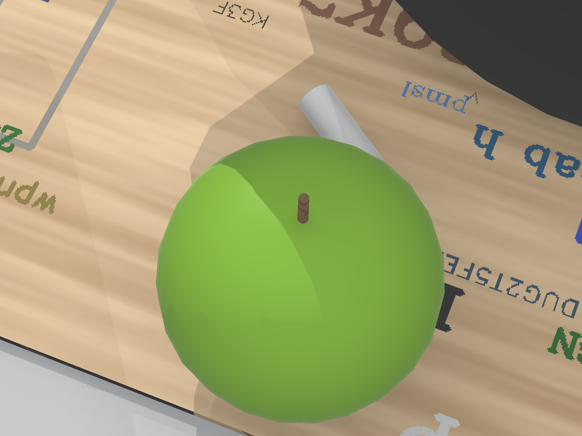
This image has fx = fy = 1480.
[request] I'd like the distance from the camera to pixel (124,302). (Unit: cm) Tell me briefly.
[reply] It's roughly 40.2 cm from the lens.
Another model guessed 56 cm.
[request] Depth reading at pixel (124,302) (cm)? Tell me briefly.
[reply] 40.2 cm or so.
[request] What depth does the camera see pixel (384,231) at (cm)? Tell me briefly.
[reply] Close to 34.3 cm.
